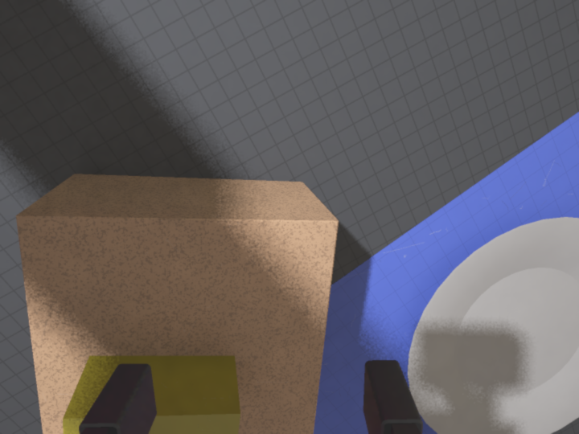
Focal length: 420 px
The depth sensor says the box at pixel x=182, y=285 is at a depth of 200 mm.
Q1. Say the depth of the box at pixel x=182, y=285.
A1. 200 mm.

